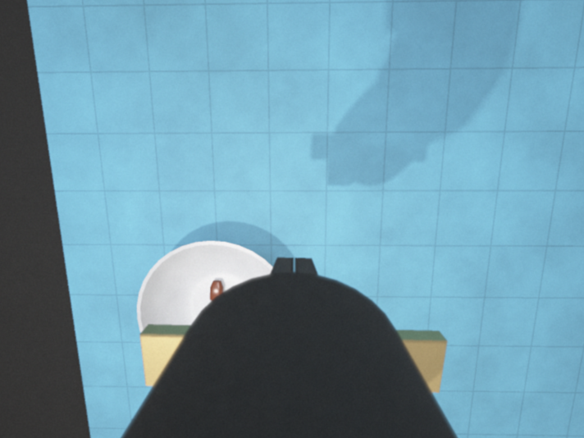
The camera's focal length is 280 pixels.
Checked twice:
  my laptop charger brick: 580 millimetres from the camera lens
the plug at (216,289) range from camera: 271 millimetres
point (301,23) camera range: 241 millimetres
